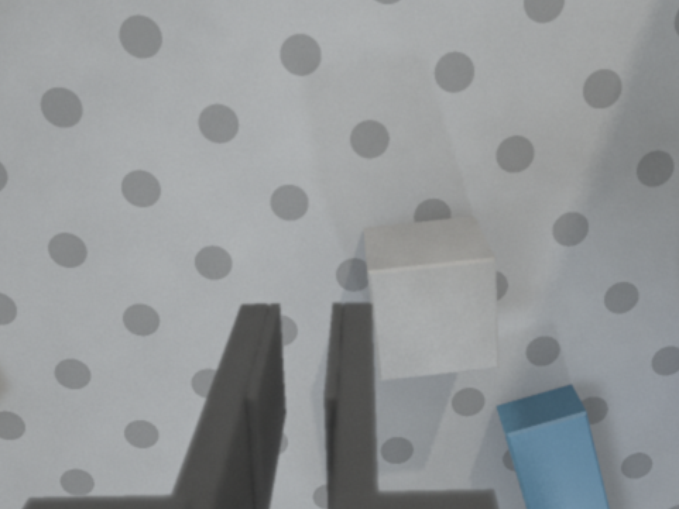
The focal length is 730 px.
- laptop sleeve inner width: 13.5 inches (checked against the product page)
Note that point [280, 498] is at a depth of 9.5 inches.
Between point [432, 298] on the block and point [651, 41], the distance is 3.5 inches.
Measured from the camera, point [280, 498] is 9.5 inches away.
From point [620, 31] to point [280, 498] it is 6.9 inches.
